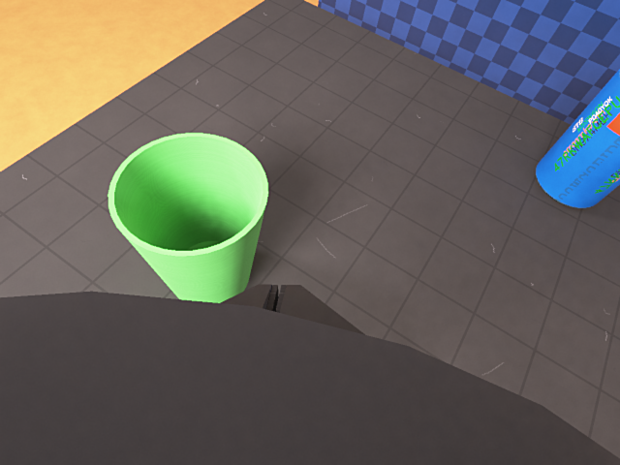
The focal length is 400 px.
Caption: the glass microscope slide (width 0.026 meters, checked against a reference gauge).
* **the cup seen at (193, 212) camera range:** 0.295 meters
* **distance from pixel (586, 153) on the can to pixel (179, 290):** 0.349 meters
